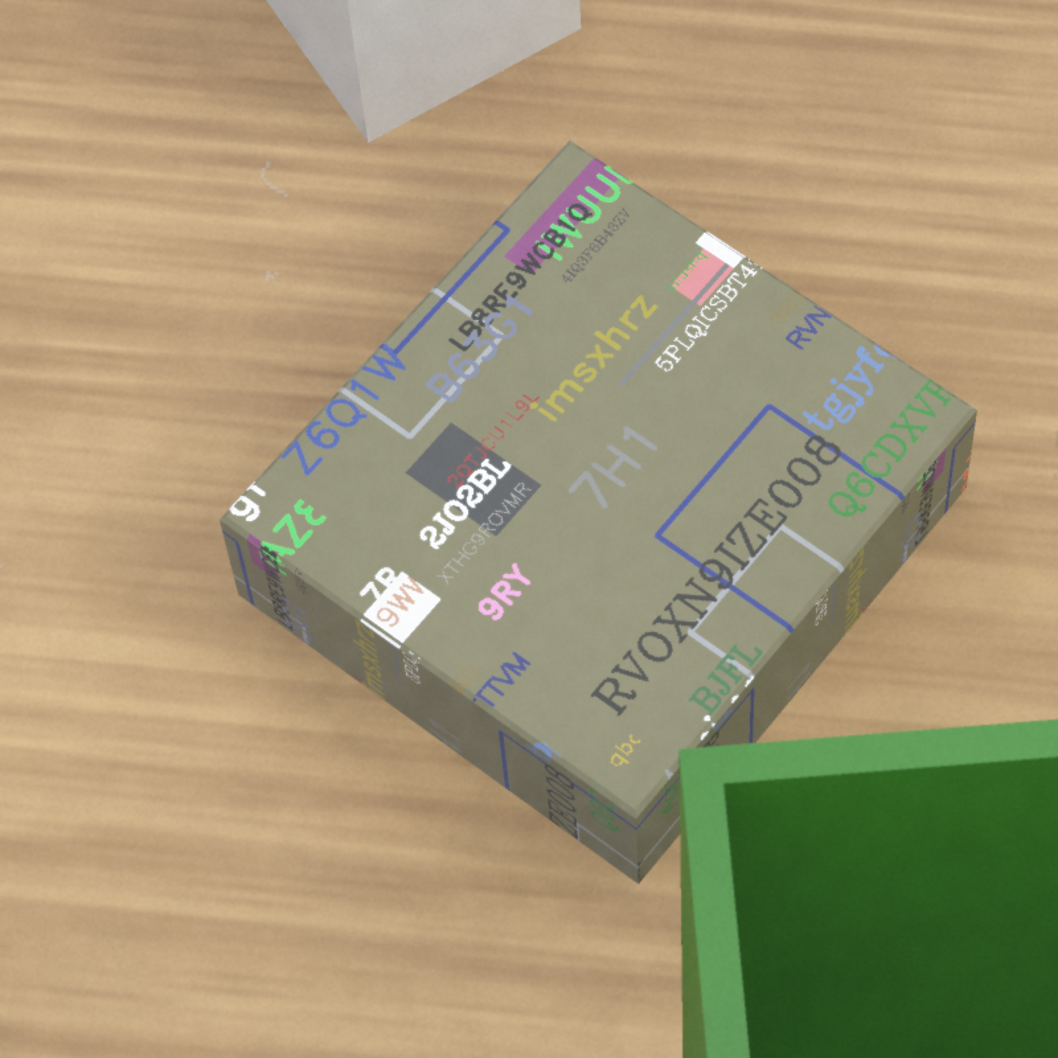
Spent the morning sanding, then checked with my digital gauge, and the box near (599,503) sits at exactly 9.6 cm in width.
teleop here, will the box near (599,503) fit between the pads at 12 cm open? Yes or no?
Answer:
yes
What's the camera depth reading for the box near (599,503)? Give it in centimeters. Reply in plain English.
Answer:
That's 65.7 cm.
